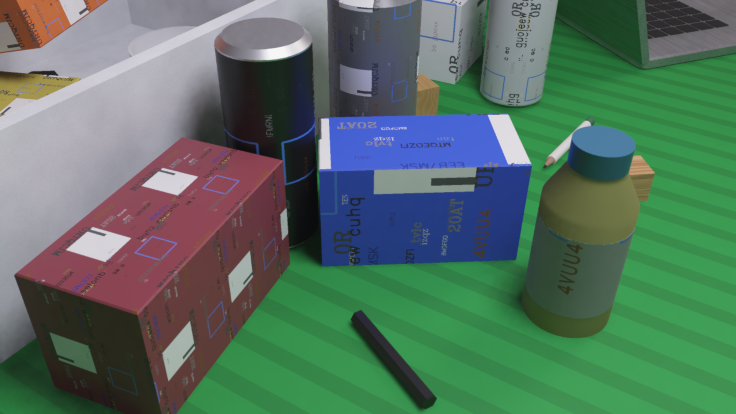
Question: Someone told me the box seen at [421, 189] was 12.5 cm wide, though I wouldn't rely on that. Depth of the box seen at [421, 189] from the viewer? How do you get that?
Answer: Physical span ~ 11.9 cm
Edge pixels: (320, 192), (528, 186)
Apparent span = sqrt((528 - 320)**2 + (192 - 186)**2) = 208 px
Focal length ~ 720 px
Depth = focal length * physical span / apparent span = 720 * 11.9 / 208 = 41.2 cm
